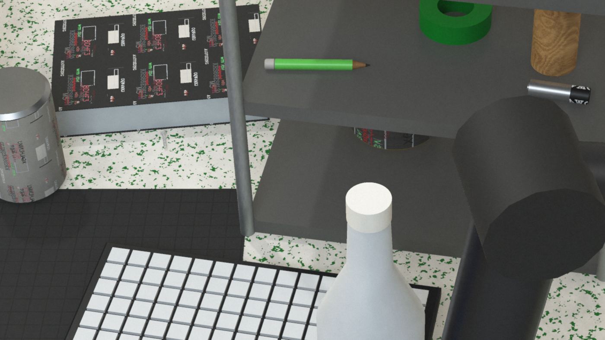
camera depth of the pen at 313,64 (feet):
4.4
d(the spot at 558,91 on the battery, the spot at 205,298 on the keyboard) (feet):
1.1
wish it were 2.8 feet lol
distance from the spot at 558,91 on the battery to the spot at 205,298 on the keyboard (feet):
1.1
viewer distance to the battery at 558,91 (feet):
4.3
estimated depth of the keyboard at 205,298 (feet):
4.4
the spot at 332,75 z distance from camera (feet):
4.4
